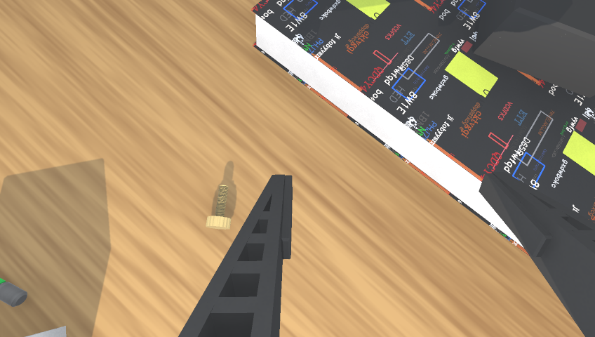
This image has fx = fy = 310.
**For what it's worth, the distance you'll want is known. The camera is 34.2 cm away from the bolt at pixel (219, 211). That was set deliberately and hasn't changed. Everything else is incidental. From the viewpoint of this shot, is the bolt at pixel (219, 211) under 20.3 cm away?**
no

